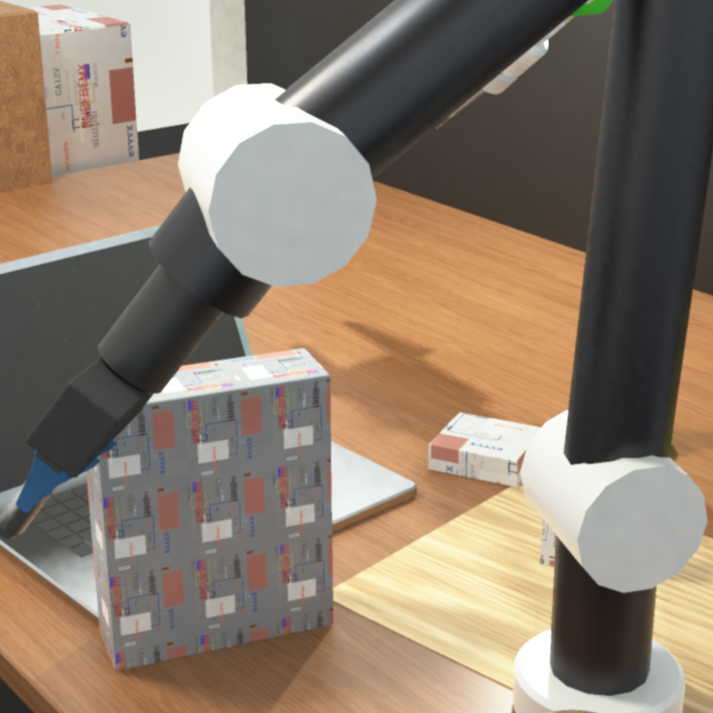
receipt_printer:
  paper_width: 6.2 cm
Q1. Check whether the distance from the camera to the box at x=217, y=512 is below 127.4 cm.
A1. yes

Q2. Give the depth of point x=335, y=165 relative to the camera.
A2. 76.9 cm

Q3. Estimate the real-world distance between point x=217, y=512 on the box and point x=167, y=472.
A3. 5.2 cm

